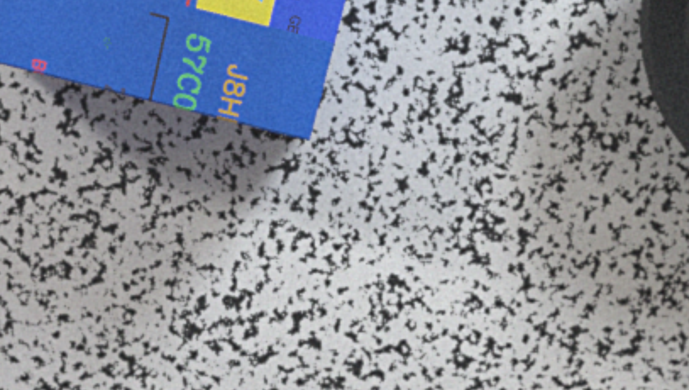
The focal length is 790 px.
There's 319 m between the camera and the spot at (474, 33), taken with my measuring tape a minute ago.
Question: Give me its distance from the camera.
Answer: About 319 millimetres, going by the photo. Is 319 m a typo?

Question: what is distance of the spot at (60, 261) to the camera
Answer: 312 millimetres.

